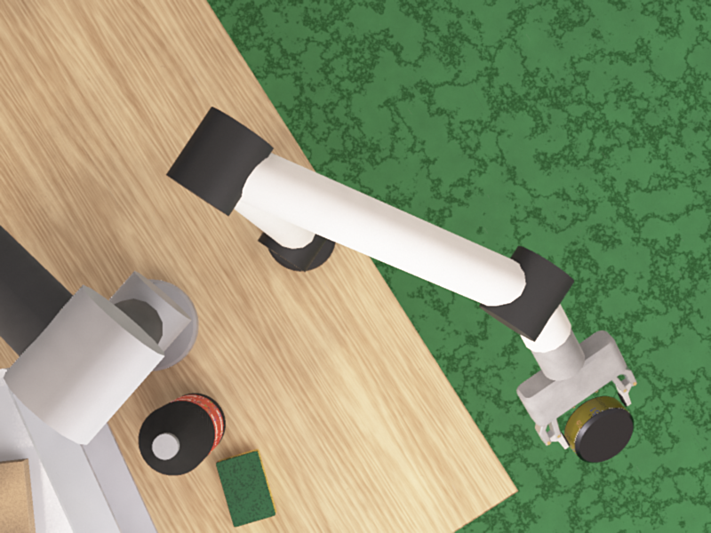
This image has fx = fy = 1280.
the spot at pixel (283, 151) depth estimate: 1.84 meters
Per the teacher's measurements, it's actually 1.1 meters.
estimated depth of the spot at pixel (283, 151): 1.1 meters
